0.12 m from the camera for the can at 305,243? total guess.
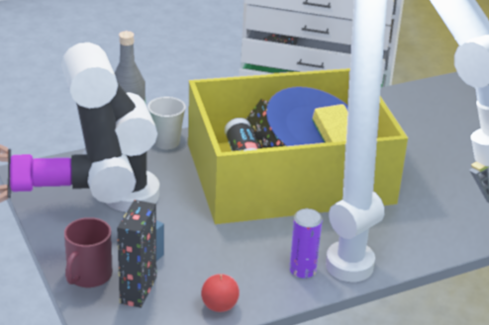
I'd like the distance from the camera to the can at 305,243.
1.87 m
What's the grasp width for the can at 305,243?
0.05 m
